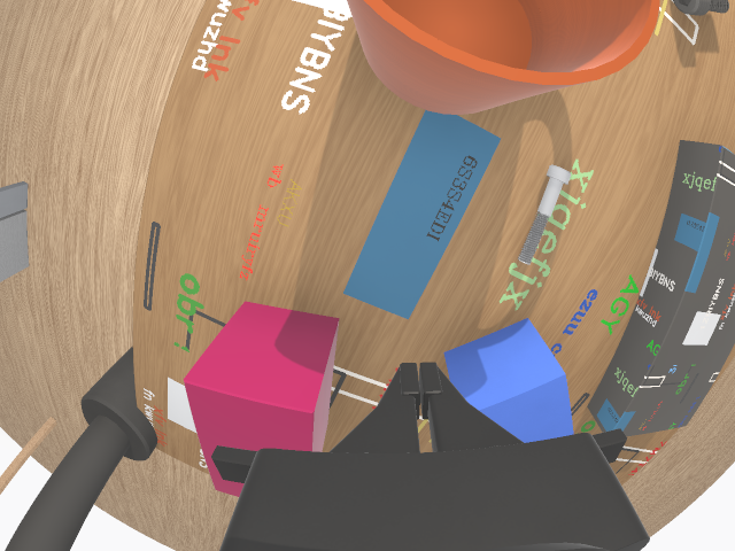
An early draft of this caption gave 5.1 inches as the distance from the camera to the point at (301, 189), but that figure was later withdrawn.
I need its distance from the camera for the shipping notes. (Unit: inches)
6.7
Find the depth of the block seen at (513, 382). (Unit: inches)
5.9
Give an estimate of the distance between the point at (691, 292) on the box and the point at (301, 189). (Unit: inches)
9.2
